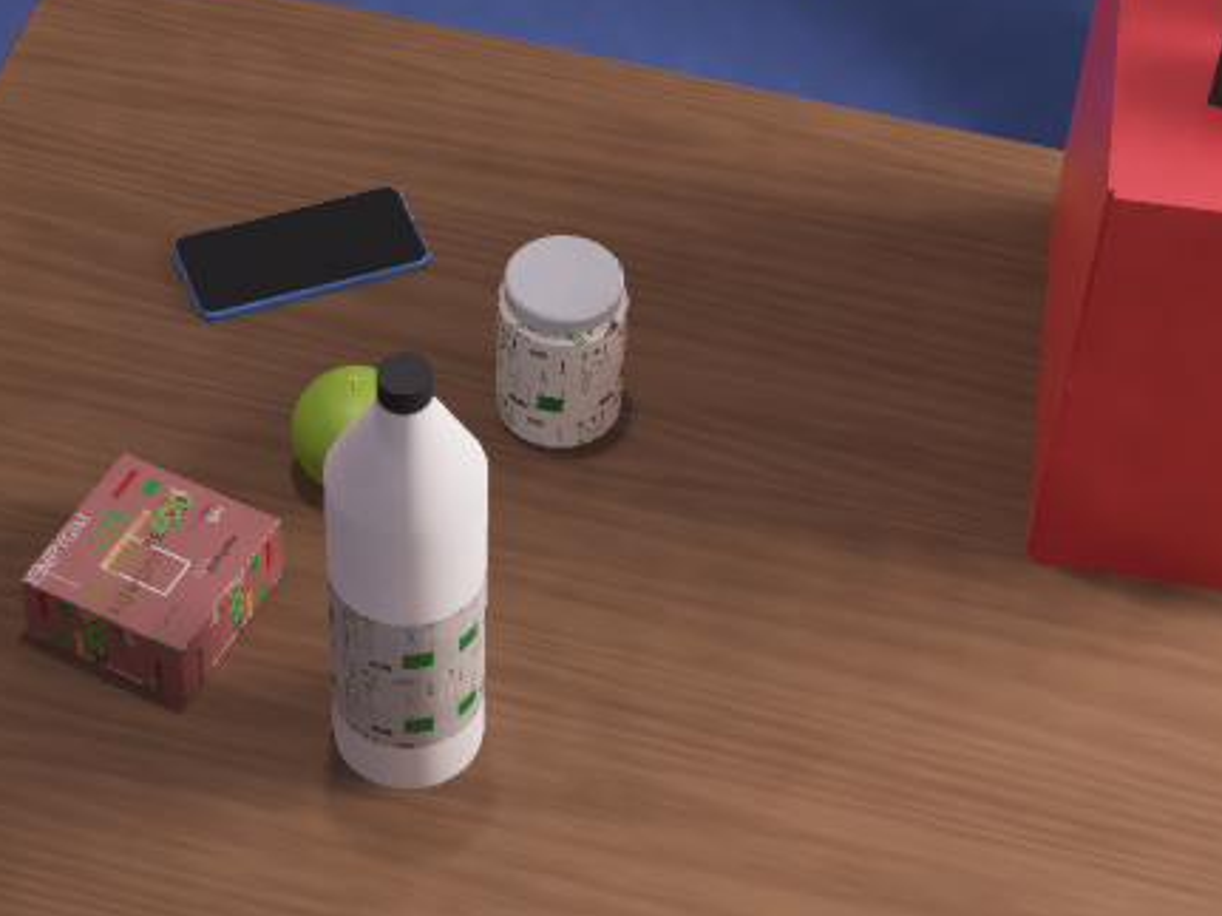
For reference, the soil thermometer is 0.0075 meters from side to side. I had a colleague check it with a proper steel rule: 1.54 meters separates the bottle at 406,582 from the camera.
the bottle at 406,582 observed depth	1.54 meters
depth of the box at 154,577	1.71 meters
